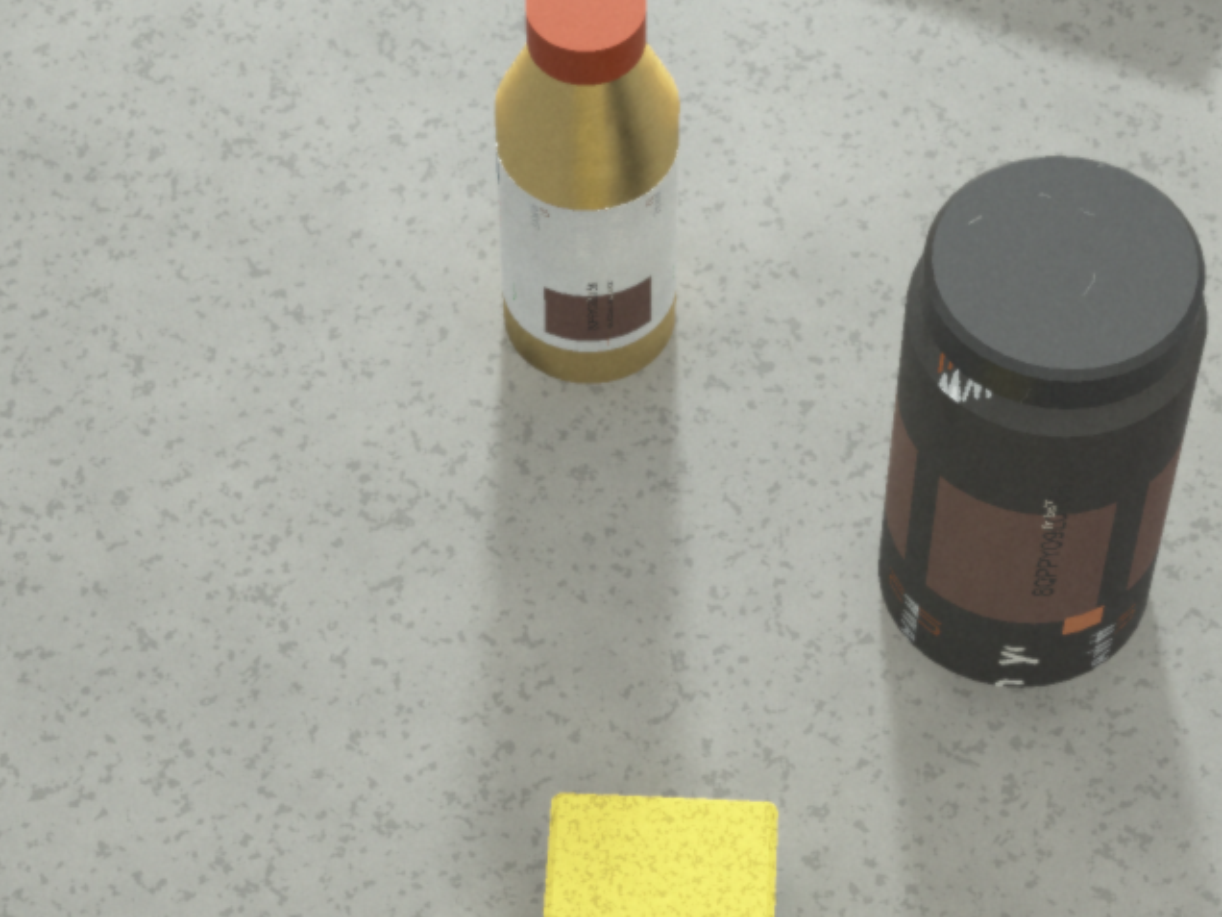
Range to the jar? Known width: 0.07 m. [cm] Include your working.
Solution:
Real size = 7.0 cm (given)
Edges: (897, 390), (1178, 452)
Size in pixels = √((1178 - 897)² + (452 - 390)²) = 288 px
Focal length ≈ 3790 px
Depth = focal length · real size / size in pixels = 3790 · 7.0 / 288 = 92.1 cm
